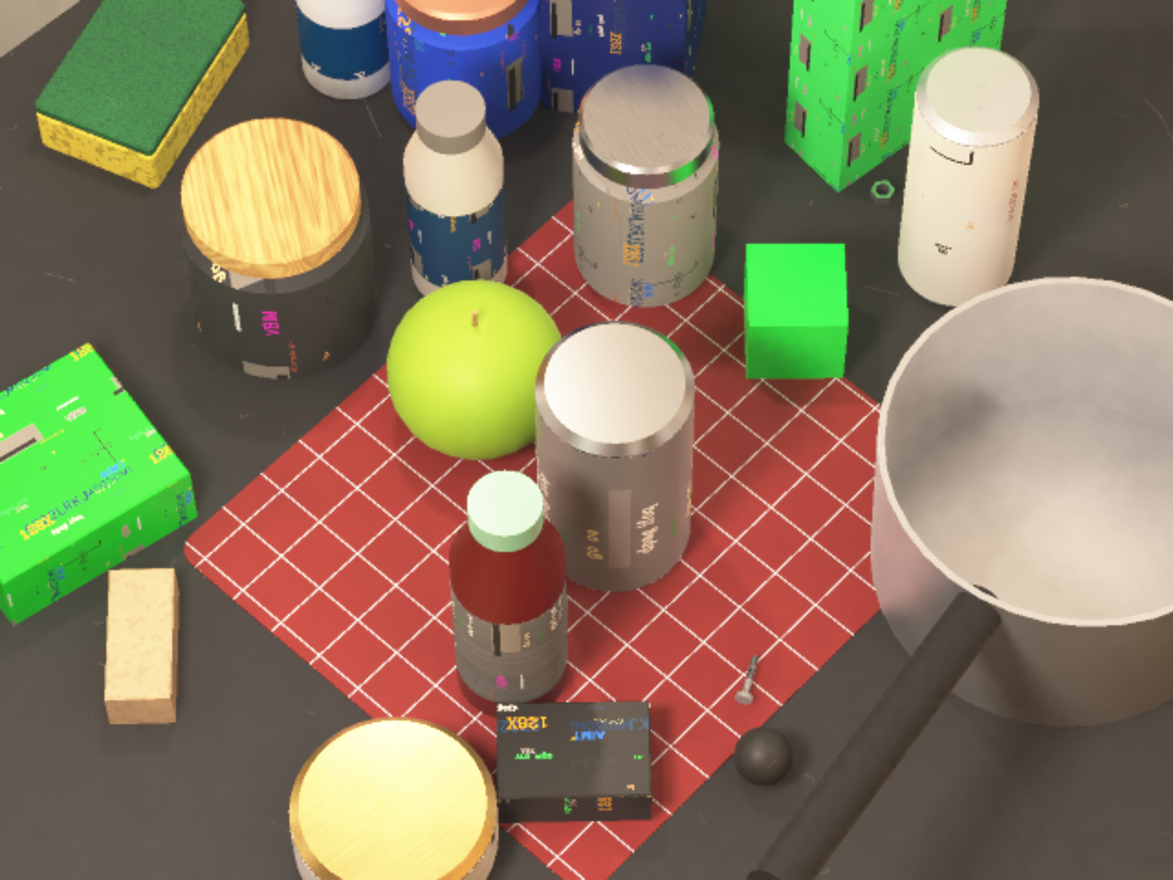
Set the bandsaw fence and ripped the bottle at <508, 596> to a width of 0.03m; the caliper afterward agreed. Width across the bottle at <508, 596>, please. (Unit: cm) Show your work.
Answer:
Real size ≈ 3.0 cm (from the question)
Answer: 3.0 cm
